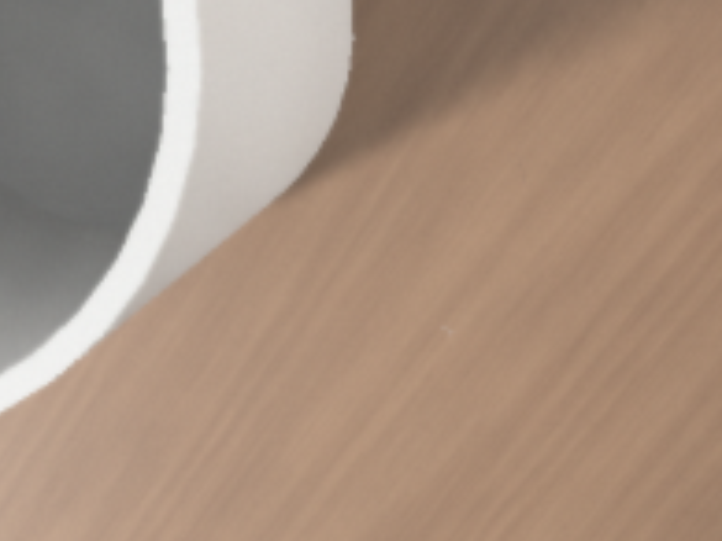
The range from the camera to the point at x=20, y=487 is 25cm.
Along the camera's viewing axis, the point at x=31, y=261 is 20.3cm out.
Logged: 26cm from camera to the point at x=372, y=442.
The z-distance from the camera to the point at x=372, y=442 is 26cm.
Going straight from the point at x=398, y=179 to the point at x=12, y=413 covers 9.5cm.
